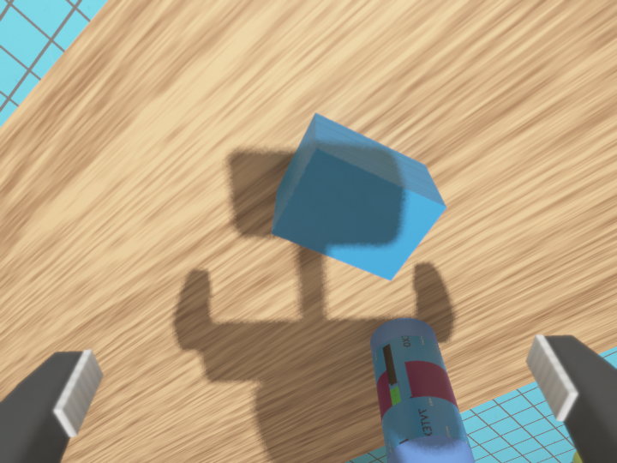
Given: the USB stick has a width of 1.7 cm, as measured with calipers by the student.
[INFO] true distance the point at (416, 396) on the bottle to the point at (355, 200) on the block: 11.7 cm
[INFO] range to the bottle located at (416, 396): 23 cm
